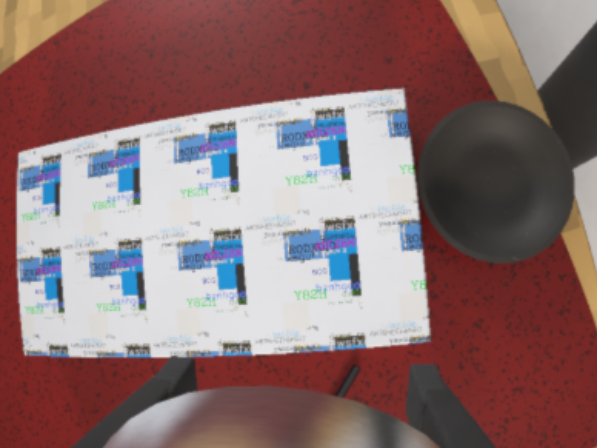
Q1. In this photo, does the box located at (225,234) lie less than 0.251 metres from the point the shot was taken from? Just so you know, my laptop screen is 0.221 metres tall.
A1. Yes

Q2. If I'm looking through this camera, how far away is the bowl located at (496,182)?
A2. 0.227 metres

